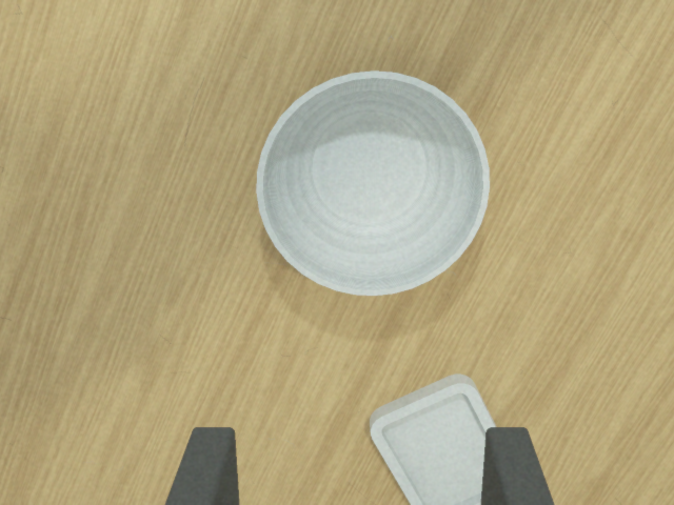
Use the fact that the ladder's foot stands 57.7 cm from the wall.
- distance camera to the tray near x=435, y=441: 45 cm
